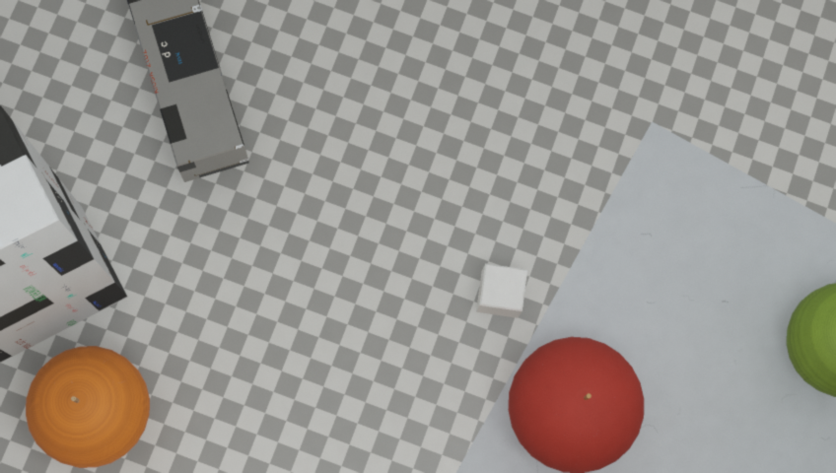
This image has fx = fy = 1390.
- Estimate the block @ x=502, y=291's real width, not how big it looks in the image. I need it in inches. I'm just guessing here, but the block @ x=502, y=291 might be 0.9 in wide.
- I'd put it at 1 in.
